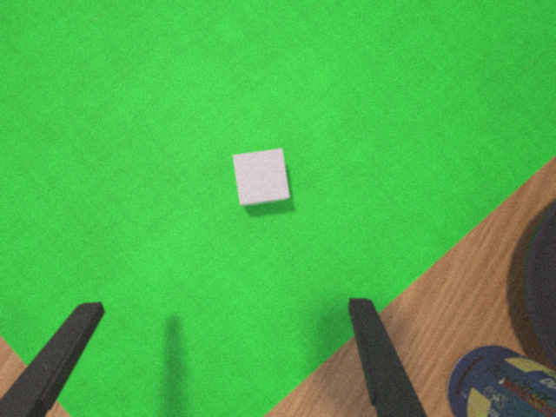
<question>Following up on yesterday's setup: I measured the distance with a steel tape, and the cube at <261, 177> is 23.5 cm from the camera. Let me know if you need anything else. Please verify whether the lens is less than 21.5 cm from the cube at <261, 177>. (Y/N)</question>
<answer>N</answer>
